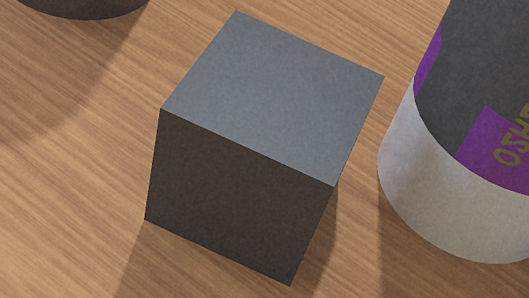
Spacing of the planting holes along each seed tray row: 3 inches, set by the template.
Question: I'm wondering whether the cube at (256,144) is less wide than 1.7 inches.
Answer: no

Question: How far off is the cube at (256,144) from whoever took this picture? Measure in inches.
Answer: About 8.2 inches from the camera.

